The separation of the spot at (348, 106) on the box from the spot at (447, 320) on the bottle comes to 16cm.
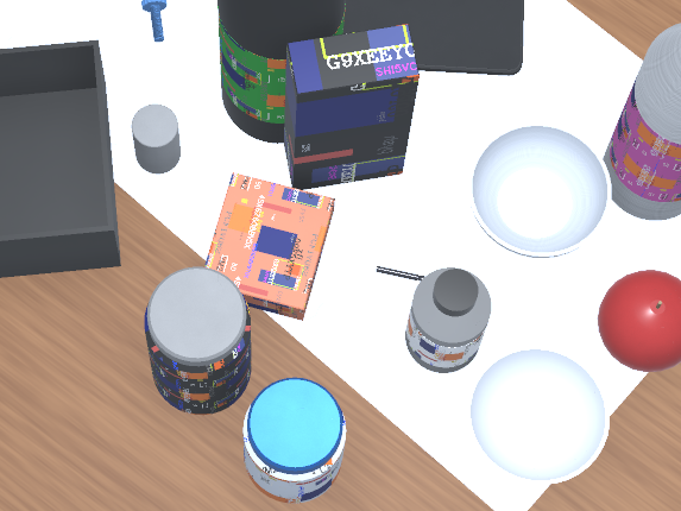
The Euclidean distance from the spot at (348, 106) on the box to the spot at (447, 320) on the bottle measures 16cm.
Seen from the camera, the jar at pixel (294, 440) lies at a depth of 143cm.
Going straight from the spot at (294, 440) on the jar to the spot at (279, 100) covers 25cm.
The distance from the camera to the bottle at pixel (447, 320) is 146cm.
